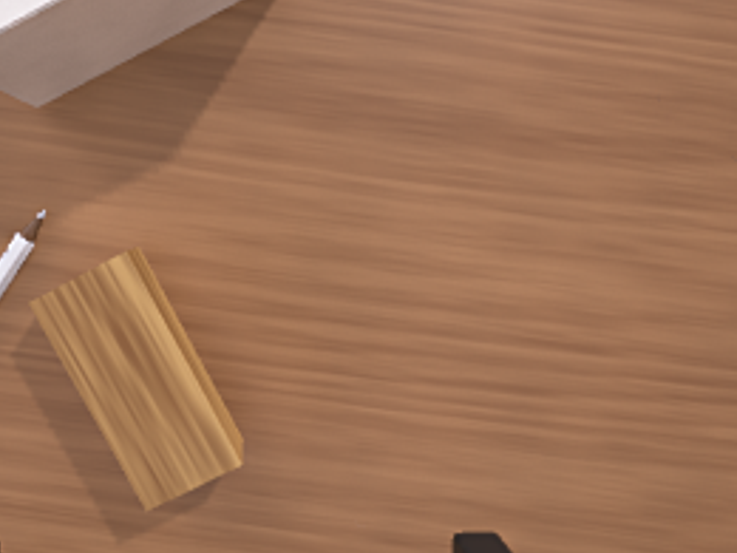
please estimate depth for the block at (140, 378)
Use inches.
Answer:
7.7 inches
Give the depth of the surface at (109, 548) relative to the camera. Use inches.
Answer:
8.8 inches
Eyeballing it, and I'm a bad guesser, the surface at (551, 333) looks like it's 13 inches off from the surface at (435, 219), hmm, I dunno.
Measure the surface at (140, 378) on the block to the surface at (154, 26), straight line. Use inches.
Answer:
4.6 inches
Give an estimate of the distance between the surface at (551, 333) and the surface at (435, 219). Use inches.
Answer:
2.4 inches
